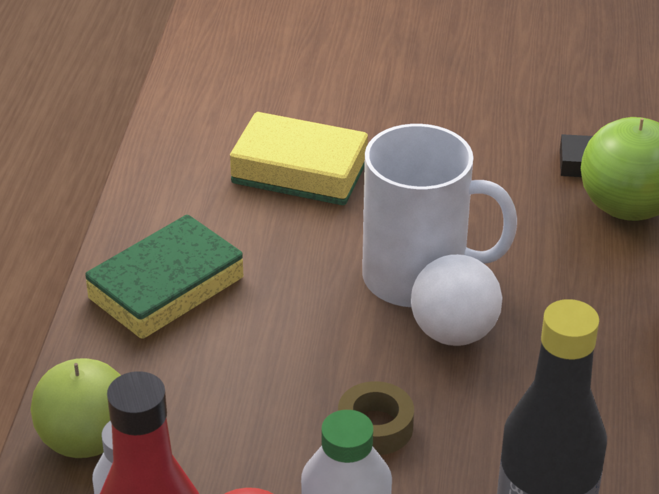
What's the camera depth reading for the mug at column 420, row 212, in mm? About 1176 mm from the camera.
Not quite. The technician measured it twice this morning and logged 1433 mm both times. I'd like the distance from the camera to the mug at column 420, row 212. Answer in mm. That's 1433 mm.
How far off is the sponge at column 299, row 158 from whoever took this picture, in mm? 1617 mm from the camera.
